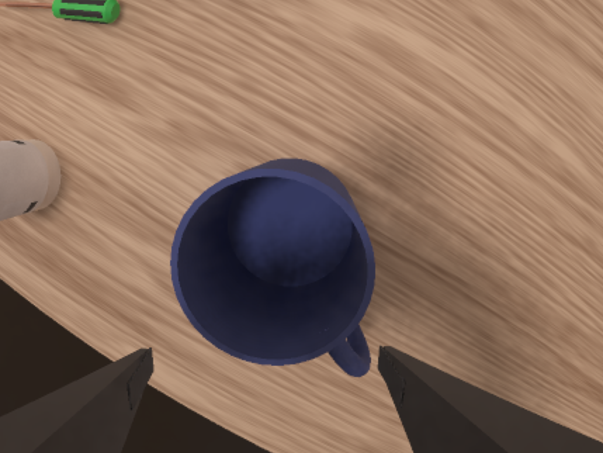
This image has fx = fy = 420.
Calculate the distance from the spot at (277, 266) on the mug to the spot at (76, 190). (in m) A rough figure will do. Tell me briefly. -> Approximately 0.15 m.
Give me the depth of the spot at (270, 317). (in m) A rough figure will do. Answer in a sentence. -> The depth is 0.21 m.
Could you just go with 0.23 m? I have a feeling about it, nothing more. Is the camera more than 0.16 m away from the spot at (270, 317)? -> Yes
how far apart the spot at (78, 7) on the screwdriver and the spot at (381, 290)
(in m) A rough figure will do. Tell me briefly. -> ~0.26 m
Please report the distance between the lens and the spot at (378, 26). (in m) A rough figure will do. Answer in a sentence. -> I'd estimate 0.23 m.
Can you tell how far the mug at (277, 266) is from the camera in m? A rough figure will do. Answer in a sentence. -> I'd say 0.26 m.
